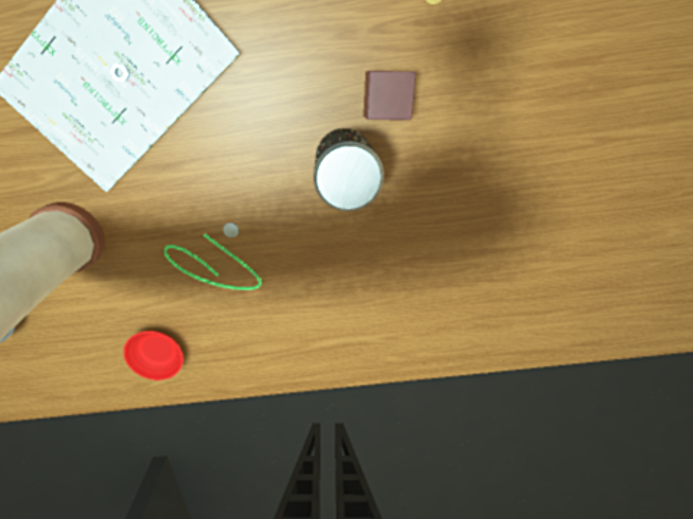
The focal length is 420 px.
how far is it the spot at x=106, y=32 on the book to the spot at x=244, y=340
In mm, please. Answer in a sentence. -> A string stretched from the spot at x=106, y=32 on the book to the spot at x=244, y=340 would measure 409 millimetres.
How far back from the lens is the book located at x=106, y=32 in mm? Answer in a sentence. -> The distance from the camera to the book located at x=106, y=32 is 426 millimetres.
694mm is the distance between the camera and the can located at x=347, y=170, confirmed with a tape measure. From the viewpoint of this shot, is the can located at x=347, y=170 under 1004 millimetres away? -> yes
